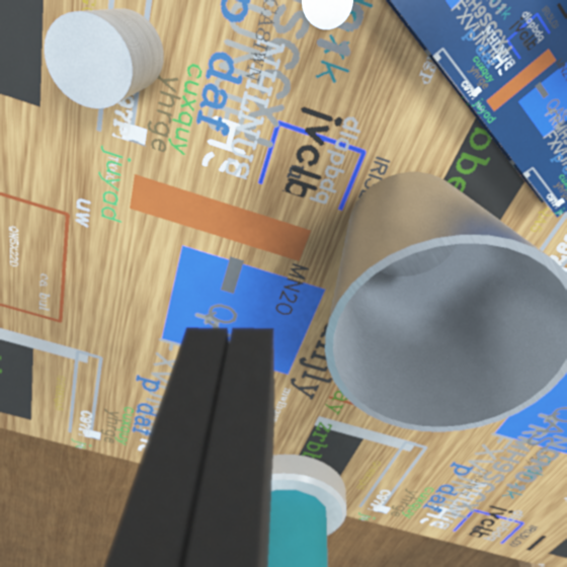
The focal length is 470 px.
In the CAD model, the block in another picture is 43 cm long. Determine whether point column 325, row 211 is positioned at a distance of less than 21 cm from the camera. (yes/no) no
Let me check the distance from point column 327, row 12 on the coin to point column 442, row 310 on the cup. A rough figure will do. about 15 cm
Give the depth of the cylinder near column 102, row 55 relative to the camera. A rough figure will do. about 18 cm
